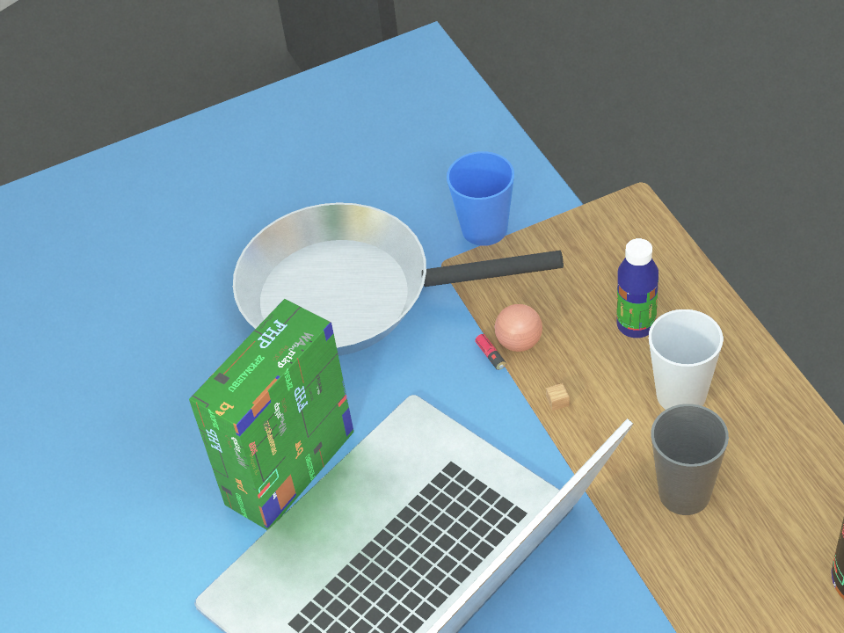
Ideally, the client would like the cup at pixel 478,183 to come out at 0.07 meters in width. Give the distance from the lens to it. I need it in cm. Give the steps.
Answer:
True size ~ 7.2 cm
Opposite edges: (453, 198), (511, 198)
Size in the image = 511 - 453 = 58 px
Focal length ~ 1510 px
Depth = focal length * true size / size in the image = 1510 * 7.2 / 58 = 187.4 cm
